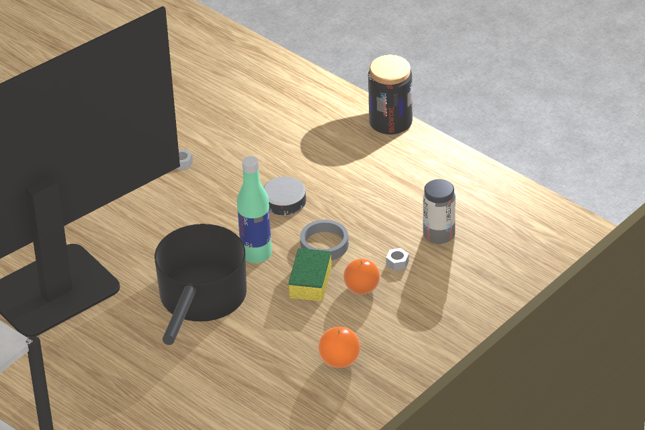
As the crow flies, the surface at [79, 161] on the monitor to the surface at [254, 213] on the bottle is 35 centimetres.
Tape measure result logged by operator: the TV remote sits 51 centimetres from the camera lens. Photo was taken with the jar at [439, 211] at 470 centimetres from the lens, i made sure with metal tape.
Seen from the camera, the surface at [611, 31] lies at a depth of 623 centimetres.
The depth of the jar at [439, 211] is 470 centimetres.
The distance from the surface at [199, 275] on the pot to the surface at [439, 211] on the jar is 47 centimetres.
